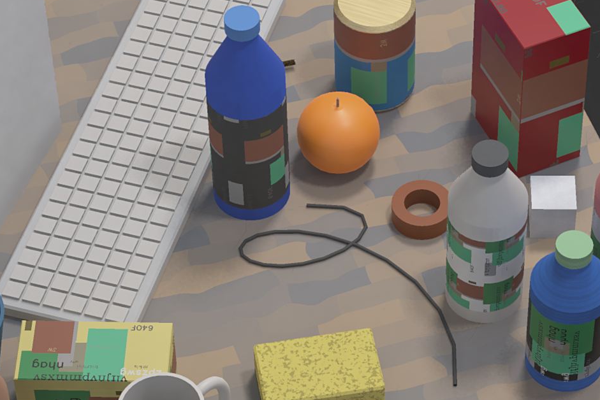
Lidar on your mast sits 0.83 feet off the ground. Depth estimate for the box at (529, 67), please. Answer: 7 feet.
